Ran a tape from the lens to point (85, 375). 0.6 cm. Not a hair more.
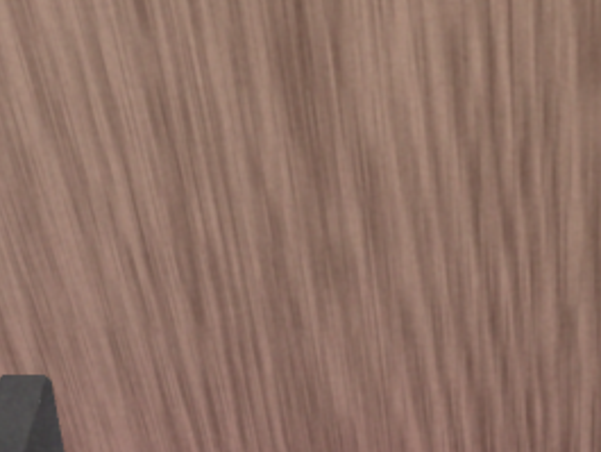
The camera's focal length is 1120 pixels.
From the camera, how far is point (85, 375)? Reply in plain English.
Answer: That 0.6 cm doesn't fit this picture. I'd estimate 0.596 m.
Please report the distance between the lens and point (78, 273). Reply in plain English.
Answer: It's 0.555 m away.
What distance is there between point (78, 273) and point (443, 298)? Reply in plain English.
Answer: ~0.181 m
